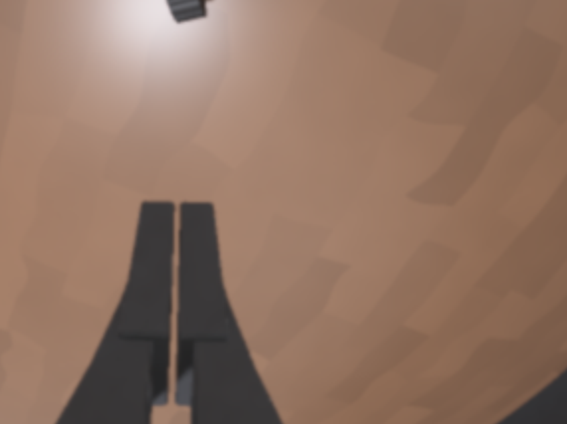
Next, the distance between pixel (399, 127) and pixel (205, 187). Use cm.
10.5
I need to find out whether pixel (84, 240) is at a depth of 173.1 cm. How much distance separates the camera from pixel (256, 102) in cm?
22.2
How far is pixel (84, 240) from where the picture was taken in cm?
27
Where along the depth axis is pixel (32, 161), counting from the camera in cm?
23.3
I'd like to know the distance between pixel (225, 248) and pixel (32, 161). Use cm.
12
